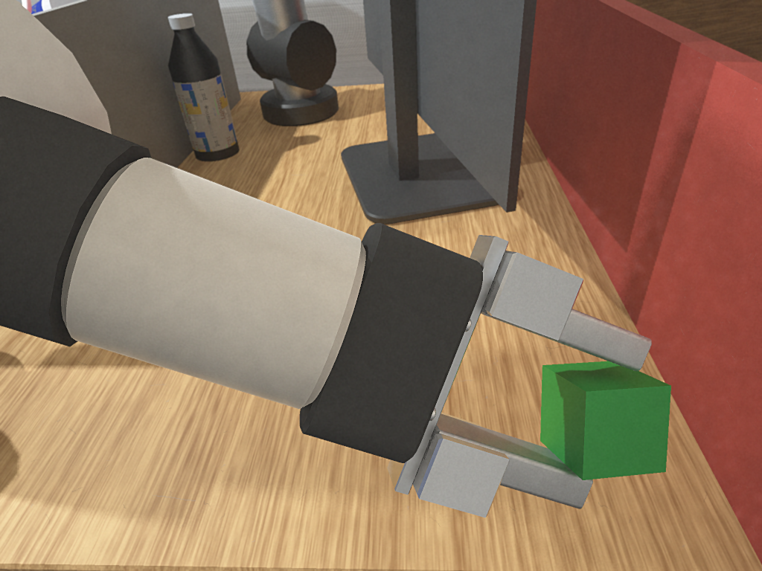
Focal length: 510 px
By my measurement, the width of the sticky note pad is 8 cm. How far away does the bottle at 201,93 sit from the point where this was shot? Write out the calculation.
Real size ≈ 6.3 cm
Edges: (176, 94), (221, 80)
Apparent size = √((221 − 176)² + (94 − 80)²) = 47 px
Distance from the camera = focal length × real size ÷ apparent size = 510 × 6.3 ÷ 47 = 68.4 cm
